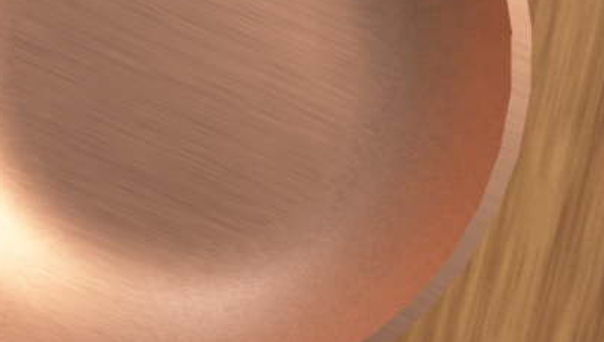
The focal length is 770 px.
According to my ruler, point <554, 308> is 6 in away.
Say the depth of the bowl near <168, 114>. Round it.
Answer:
About 6 in.
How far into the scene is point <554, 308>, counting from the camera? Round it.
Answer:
6 in.
